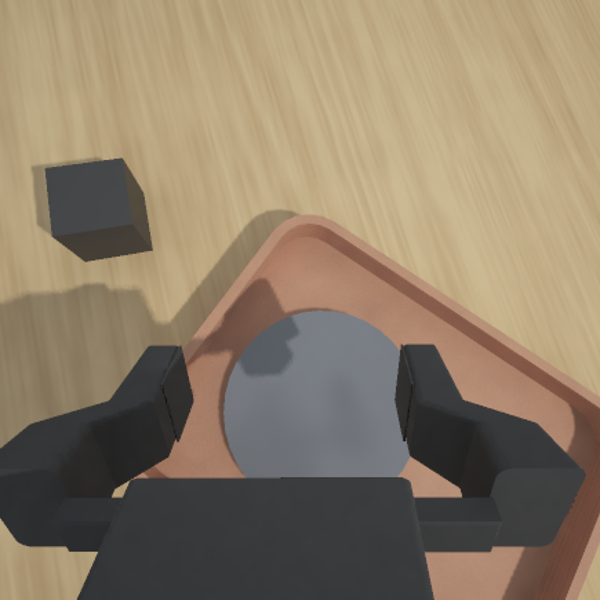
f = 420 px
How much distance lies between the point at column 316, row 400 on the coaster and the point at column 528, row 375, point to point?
4.1 inches
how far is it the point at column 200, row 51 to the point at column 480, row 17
6.6 inches
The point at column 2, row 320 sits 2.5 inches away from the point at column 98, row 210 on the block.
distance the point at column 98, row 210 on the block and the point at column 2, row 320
2.5 inches
